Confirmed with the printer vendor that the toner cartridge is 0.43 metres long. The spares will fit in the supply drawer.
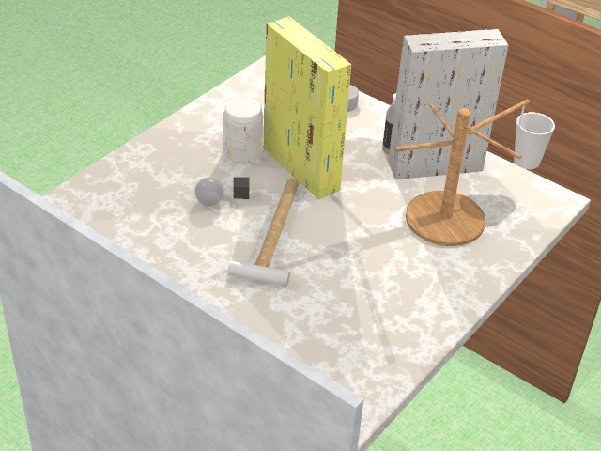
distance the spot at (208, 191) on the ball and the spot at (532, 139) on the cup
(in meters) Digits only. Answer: 0.62
